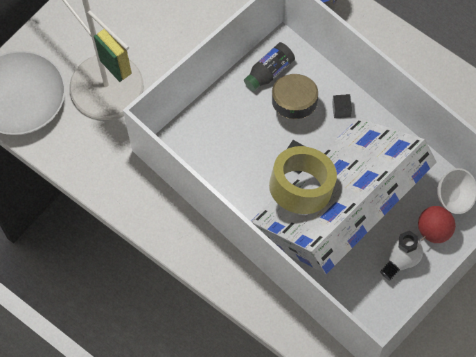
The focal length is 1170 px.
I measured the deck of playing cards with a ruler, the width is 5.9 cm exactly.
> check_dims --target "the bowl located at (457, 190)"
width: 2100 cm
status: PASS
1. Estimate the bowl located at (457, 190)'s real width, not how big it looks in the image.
2100 cm can't be right. It looks like about 8 cm.
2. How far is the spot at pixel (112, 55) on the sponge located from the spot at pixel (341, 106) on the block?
47 cm.
